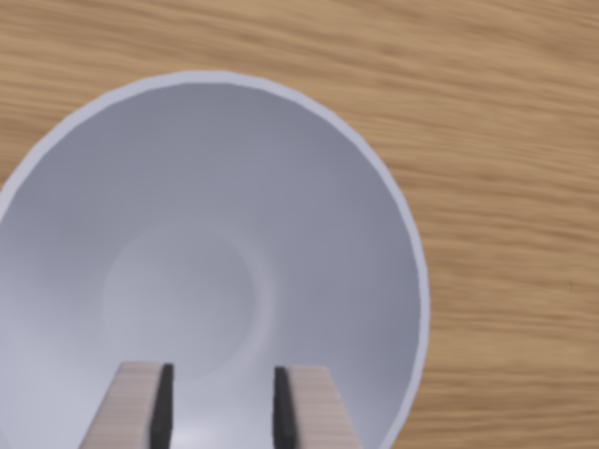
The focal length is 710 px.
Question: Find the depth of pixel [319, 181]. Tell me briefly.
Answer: Maybe 22.1 cm.

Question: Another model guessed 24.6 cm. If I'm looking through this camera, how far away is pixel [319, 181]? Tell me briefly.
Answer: It's roughly 22.1 cm from the lens.

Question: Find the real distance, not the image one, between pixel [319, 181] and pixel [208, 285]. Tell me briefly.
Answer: Close to 4.8 cm.

